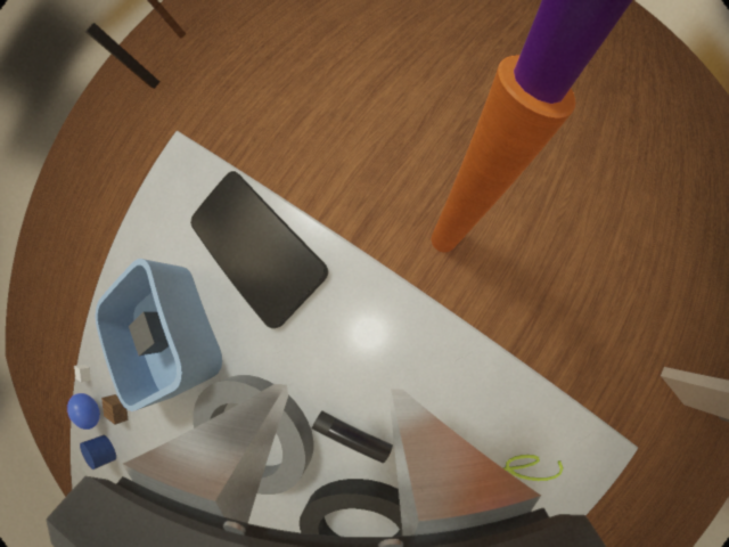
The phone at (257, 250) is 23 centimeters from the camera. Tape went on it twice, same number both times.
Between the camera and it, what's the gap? 23 centimeters
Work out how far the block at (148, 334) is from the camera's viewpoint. 20.8 centimeters
